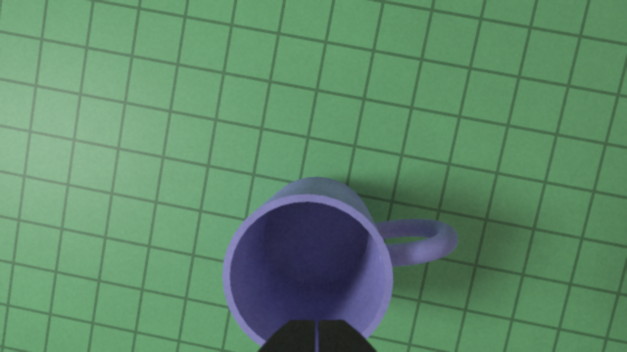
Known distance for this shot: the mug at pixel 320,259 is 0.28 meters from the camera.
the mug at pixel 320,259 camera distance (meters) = 0.28
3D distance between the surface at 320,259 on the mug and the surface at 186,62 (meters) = 0.16
